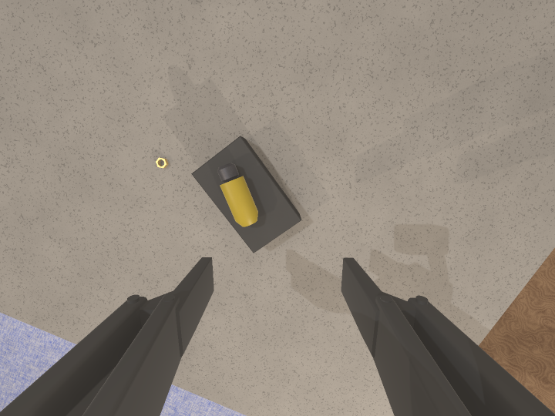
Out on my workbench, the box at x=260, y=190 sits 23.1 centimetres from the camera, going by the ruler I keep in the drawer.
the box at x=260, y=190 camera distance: 23.1 centimetres
